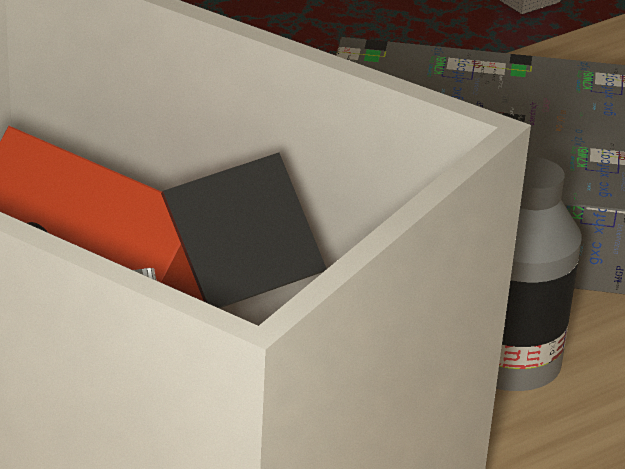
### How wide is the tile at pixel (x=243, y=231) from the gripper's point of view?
roughly 57 mm

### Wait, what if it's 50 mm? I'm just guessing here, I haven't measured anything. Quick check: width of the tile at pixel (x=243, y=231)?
Around 57 mm across.

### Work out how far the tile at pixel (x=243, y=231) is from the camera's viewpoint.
Approximately 880 mm.

